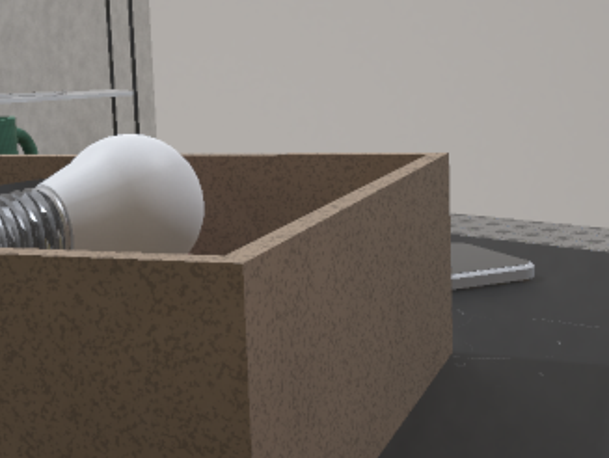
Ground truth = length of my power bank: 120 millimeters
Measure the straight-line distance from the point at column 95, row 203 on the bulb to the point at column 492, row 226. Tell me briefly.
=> 5293 millimeters
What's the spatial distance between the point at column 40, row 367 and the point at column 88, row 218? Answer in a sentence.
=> It comes to 83 millimeters.
